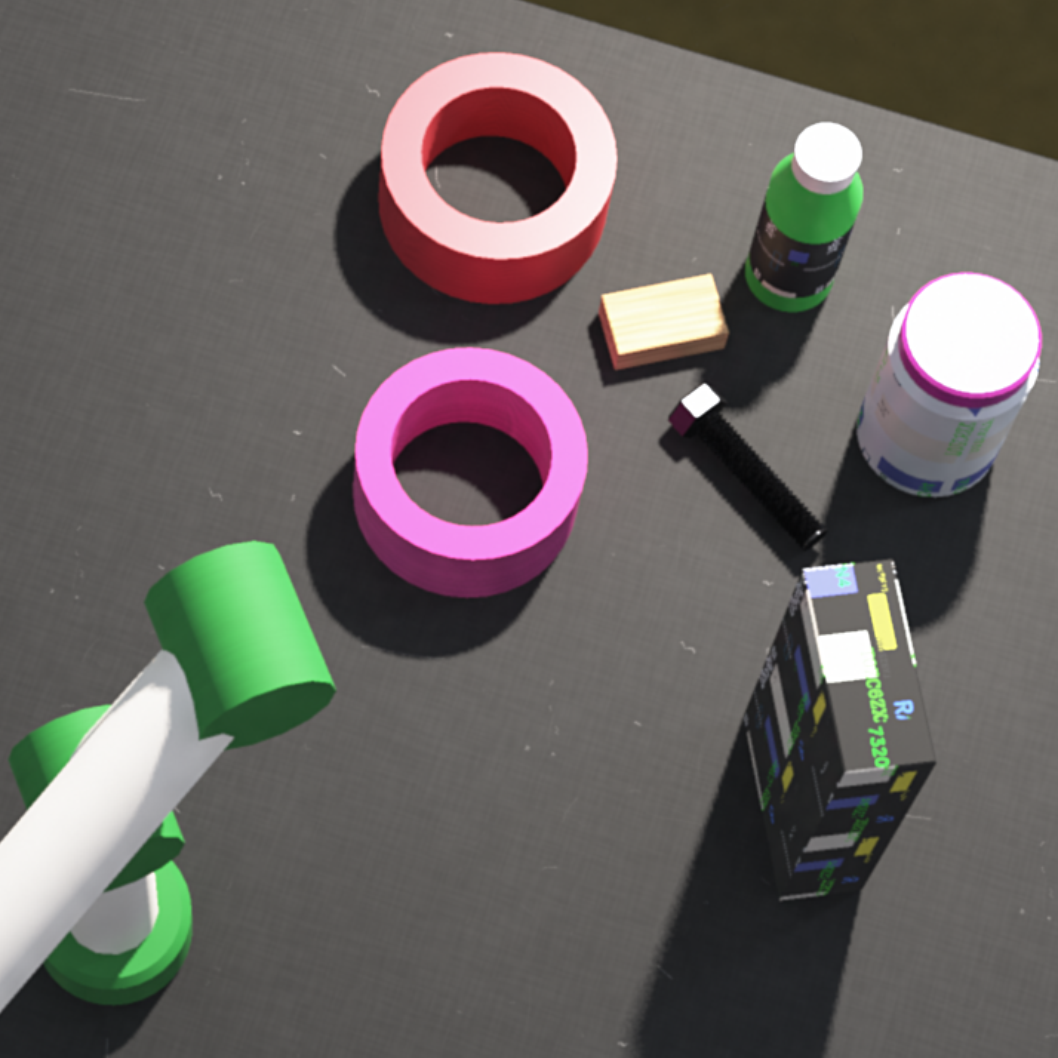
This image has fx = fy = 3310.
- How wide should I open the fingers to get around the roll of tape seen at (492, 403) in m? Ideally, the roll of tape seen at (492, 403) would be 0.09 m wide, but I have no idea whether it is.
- approximately 0.11 m
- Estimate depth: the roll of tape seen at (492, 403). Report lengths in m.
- approximately 1.59 m
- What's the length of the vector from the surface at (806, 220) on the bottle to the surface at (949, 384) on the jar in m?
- approximately 0.11 m
